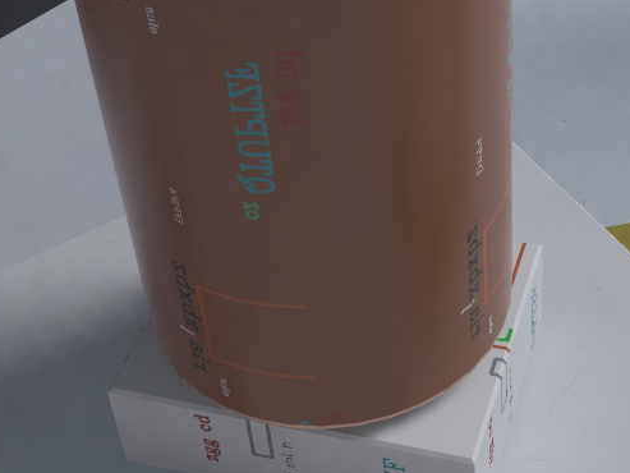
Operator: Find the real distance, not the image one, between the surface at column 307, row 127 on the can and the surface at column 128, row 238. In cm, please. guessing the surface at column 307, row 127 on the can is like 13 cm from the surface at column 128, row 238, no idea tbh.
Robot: 14.3
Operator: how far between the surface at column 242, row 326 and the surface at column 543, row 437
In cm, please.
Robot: 8
